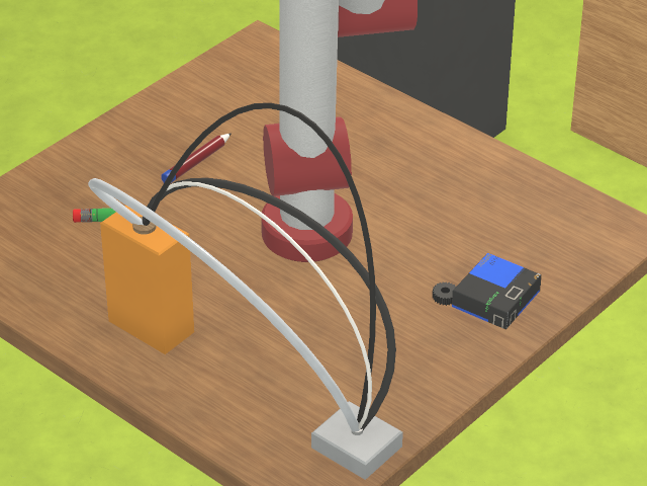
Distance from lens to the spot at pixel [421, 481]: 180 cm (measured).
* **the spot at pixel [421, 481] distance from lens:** 180 cm
